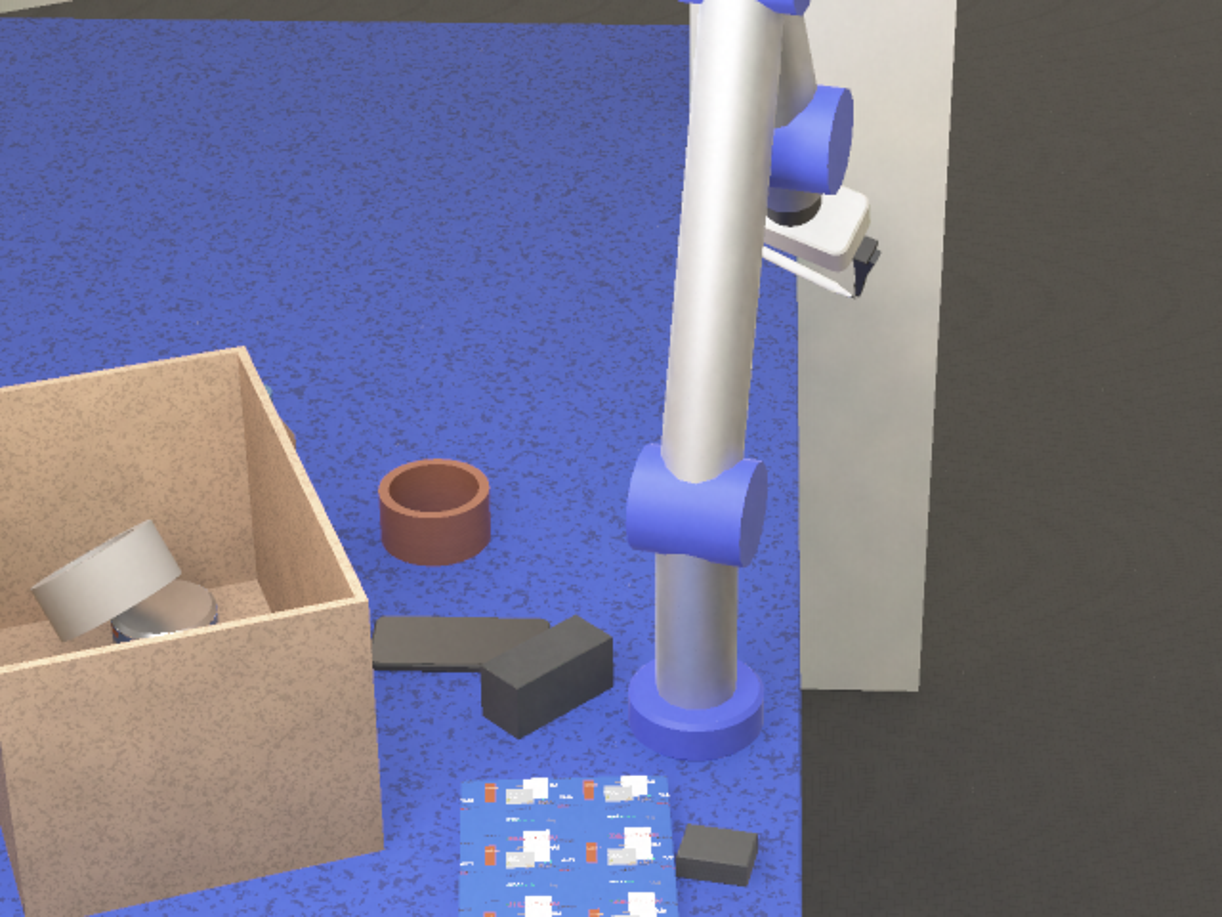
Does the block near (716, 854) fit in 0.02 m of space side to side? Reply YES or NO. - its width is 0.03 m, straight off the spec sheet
NO

